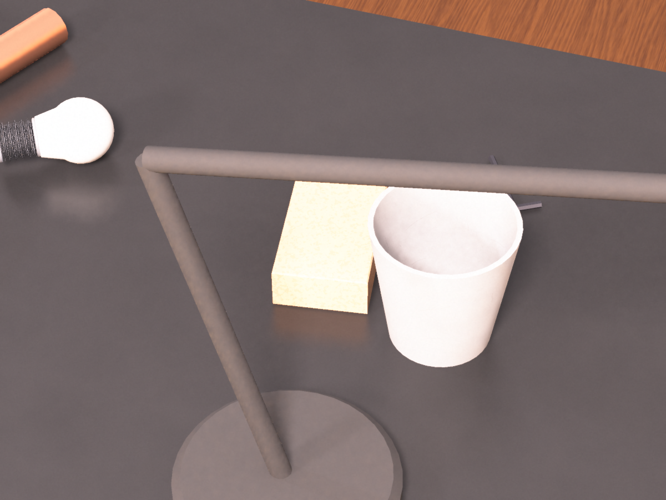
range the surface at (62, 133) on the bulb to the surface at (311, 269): 19 centimeters.
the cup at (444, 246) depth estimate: 100 centimeters.
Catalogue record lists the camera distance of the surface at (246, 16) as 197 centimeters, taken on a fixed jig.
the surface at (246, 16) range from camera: 197 centimeters.
